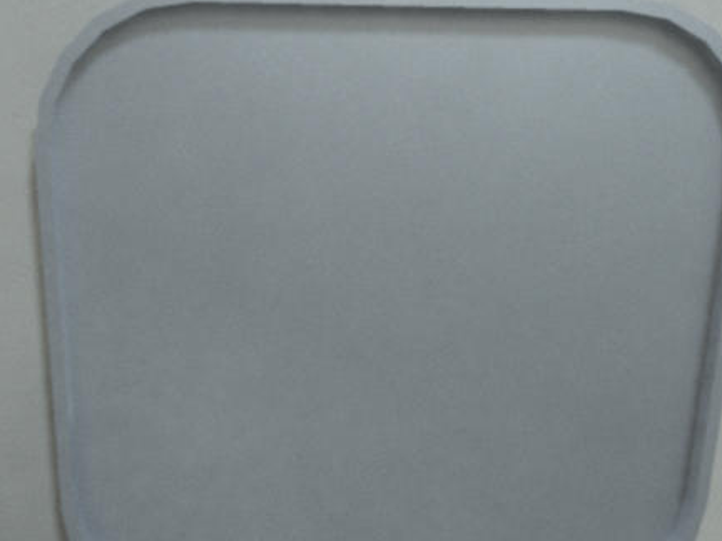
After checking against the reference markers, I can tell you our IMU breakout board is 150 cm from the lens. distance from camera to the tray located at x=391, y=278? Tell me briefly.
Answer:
Somewhere near 31.7 cm.
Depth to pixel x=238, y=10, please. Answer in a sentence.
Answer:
The depth is 28.7 cm.
